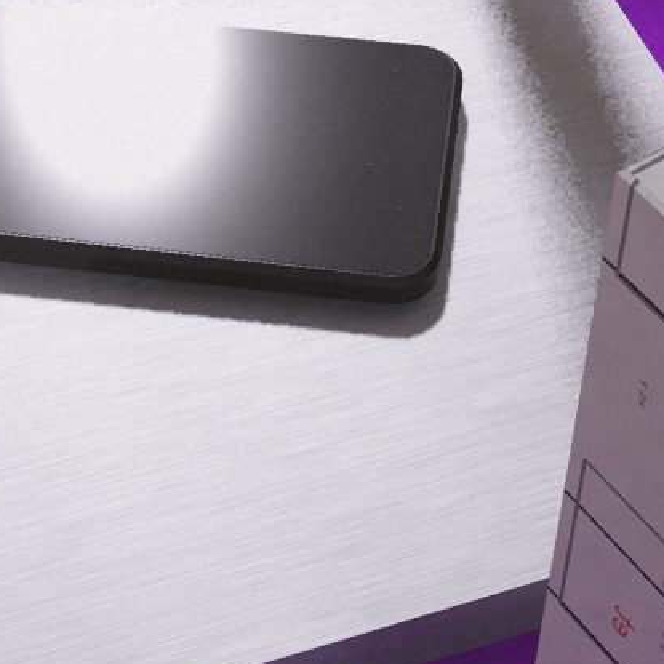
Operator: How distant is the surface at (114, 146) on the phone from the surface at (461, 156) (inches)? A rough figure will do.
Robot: 3in
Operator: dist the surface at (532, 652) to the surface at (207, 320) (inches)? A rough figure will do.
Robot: 3in
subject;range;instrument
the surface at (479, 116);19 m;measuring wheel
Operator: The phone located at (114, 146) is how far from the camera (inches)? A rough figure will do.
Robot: 18in
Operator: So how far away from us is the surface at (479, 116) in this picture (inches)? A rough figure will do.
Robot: 19 m can't be right. It looks like about 19in.
